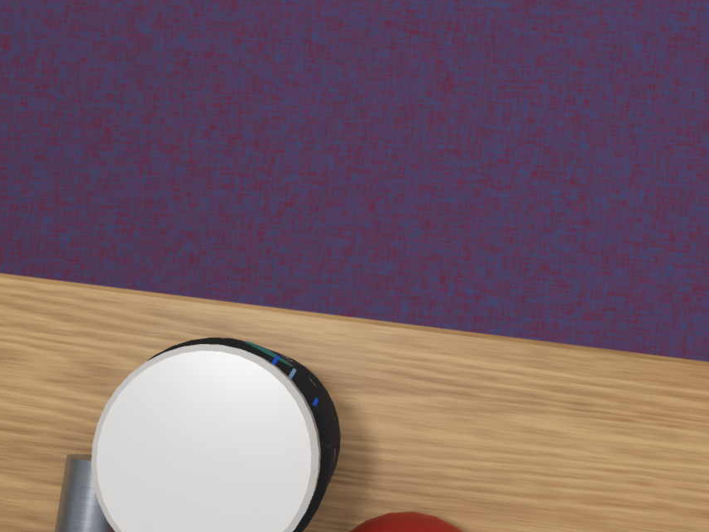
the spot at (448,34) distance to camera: 105.5 cm.
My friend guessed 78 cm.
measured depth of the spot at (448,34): 105.5 cm.
